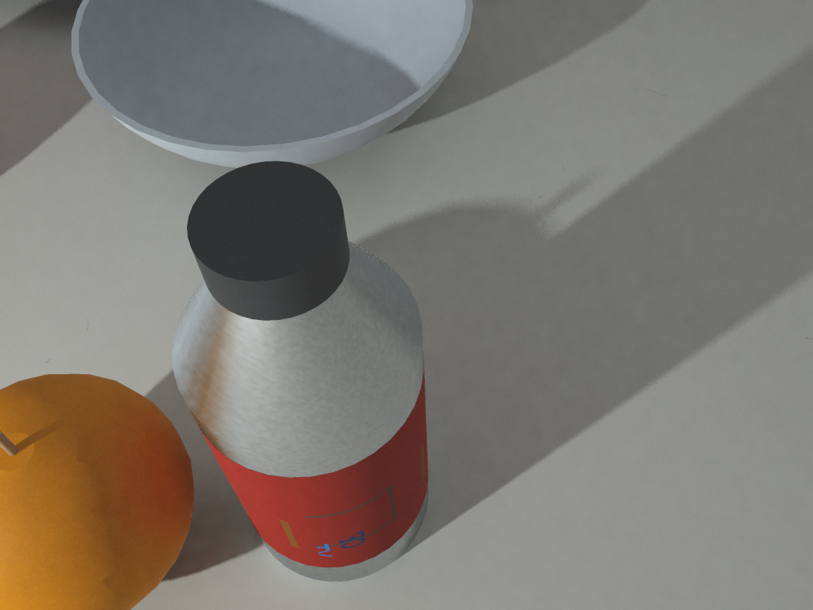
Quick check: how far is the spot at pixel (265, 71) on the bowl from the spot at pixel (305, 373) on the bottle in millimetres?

255

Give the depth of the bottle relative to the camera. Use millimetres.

169

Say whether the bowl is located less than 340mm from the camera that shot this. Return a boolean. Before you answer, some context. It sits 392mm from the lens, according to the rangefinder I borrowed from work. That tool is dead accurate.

False

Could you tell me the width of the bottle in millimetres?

57

